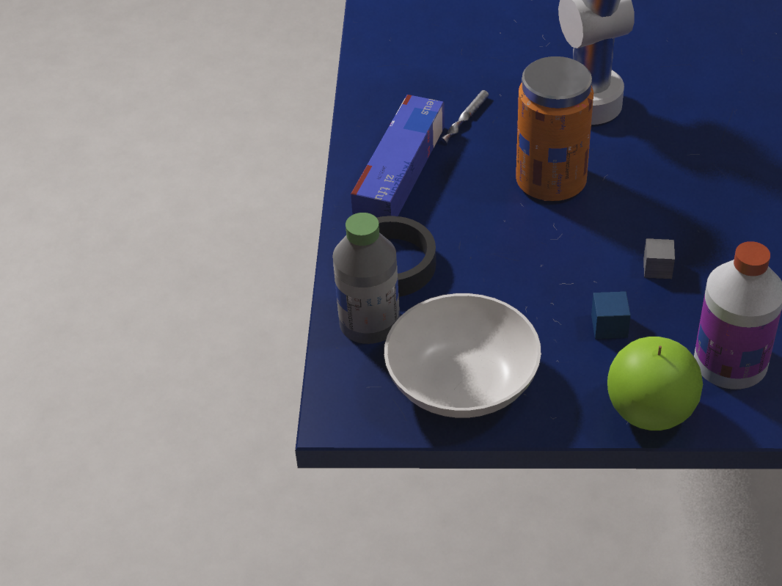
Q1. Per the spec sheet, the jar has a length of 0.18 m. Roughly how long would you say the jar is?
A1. 0.18 m.

